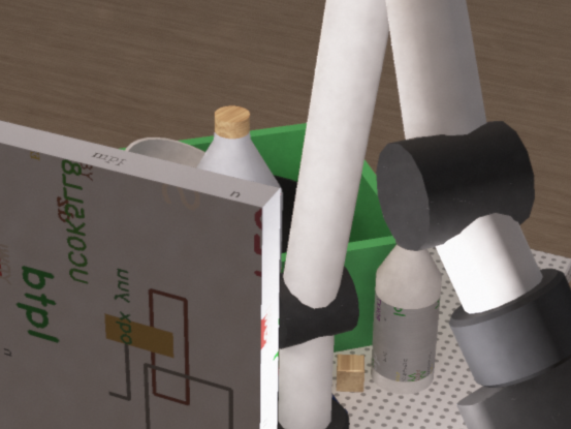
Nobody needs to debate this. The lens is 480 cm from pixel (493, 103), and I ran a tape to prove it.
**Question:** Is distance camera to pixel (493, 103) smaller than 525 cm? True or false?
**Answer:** true

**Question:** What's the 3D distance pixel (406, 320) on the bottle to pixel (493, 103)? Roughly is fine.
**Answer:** approximately 309 cm

